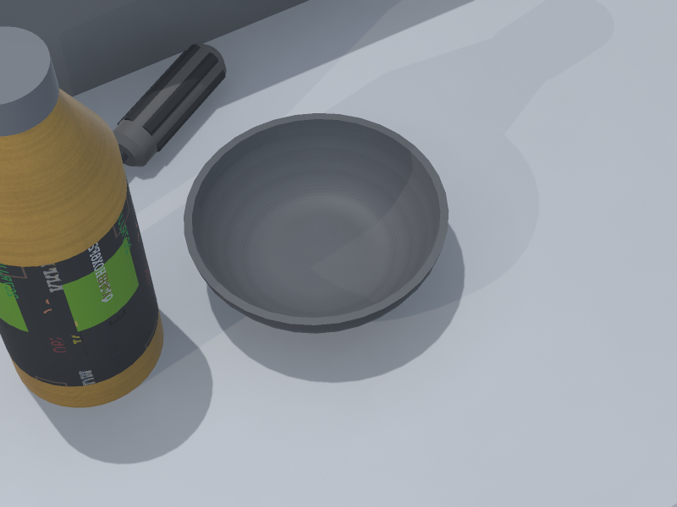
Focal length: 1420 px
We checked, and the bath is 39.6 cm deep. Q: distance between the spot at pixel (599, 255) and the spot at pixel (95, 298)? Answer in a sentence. The direct distance between the spot at pixel (599, 255) and the spot at pixel (95, 298) works out to 19.2 cm.
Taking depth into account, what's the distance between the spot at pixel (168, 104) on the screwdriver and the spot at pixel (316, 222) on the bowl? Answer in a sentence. In the real scene, the spot at pixel (168, 104) on the screwdriver and the spot at pixel (316, 222) on the bowl are separated by 7.7 cm, point to point.
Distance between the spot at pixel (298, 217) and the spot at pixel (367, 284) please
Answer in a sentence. Taking depth into account, the spot at pixel (298, 217) and the spot at pixel (367, 284) are 4.1 cm apart.
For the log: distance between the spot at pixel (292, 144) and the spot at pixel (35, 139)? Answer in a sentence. The distance from the spot at pixel (292, 144) to the spot at pixel (35, 139) is 15.3 cm.
